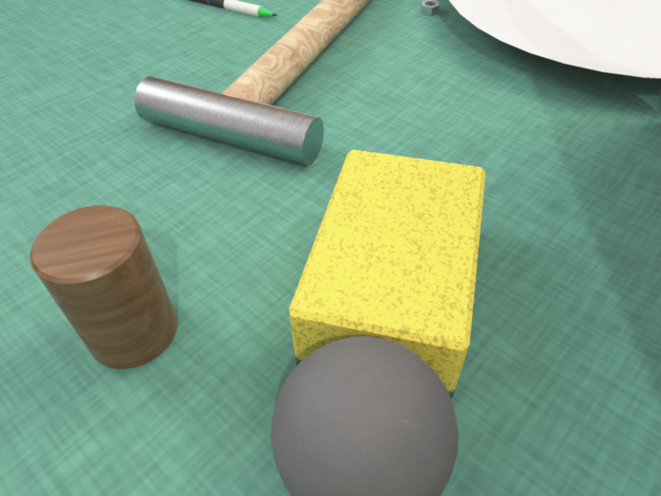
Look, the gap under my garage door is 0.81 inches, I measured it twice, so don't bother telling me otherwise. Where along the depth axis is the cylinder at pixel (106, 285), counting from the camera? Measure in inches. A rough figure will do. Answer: 7 inches
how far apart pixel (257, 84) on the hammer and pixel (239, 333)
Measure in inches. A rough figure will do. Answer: 6 inches
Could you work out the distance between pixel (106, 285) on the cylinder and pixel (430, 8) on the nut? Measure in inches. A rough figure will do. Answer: 14 inches
